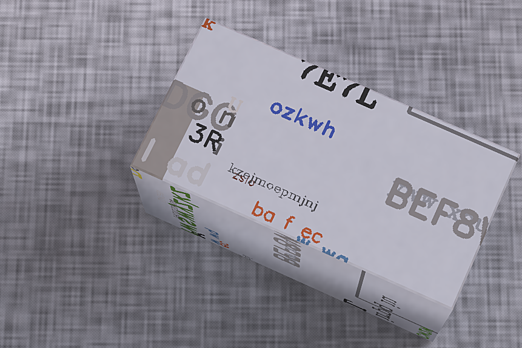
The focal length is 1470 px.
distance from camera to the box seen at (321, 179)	57.8 centimeters
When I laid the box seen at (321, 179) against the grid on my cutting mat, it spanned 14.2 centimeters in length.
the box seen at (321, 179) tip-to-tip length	14.2 centimeters
